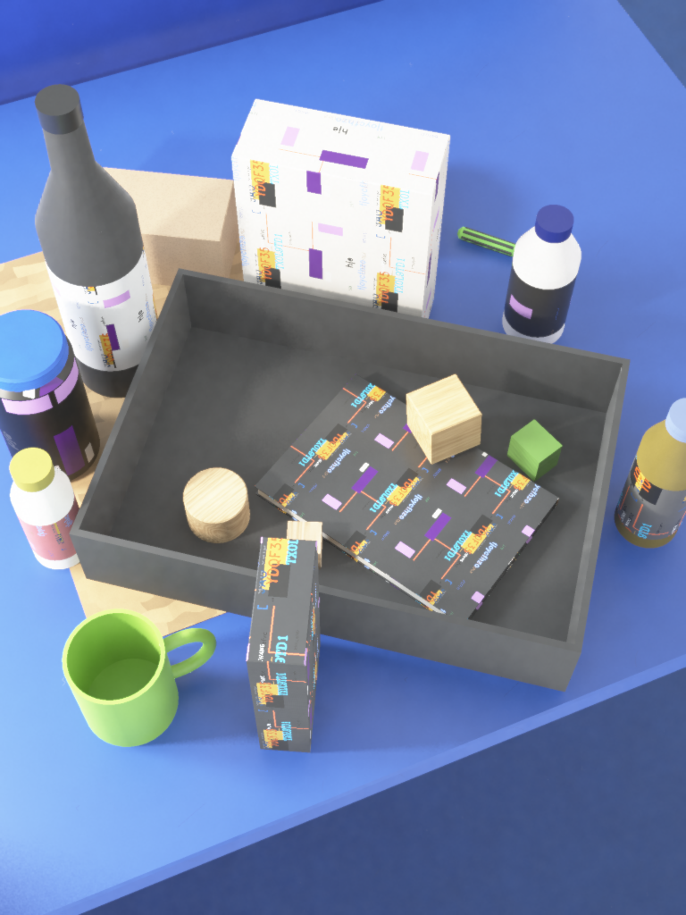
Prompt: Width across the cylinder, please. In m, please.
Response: Around 0.048 meters, I'd say.

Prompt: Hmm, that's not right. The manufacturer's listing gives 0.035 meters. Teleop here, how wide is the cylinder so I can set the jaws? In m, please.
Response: According to the information above, 0.035 meters.

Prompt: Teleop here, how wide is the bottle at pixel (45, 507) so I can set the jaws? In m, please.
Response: 0.032 meters wide.

